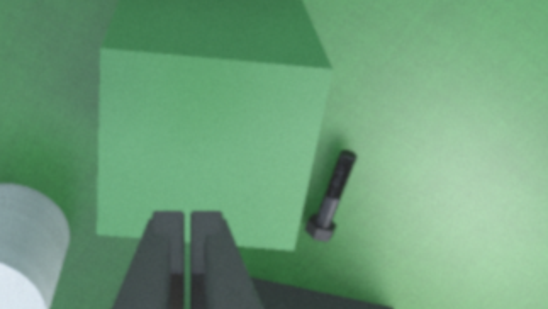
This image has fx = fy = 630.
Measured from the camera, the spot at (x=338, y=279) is 24.7cm away.
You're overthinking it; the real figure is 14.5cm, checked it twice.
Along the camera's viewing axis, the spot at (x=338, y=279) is 14.5cm out.
